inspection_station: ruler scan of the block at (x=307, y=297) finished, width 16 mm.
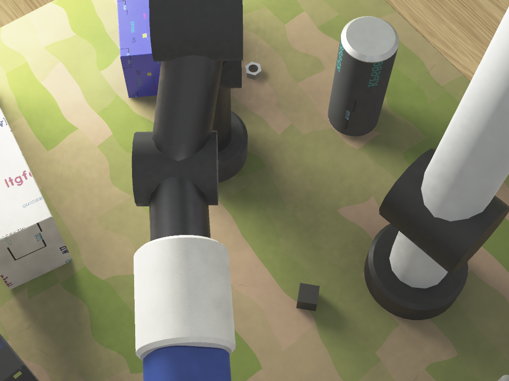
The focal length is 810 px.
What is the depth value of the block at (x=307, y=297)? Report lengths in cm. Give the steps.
Actual size = 1.6 cm, as given
Endpoints: (298, 295), (318, 298)
Apparent size = √((318 - 298)² + (298 - 295)²) = 20 px
Distance from the camera = focal length · actual size / apparent size = 810 · 1.6 / 20 = 64.8 cm
